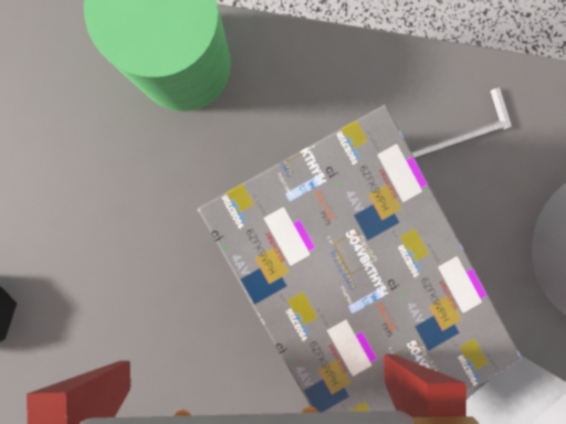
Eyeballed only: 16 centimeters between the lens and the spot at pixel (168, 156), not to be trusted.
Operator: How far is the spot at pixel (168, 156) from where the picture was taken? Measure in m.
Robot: 0.225
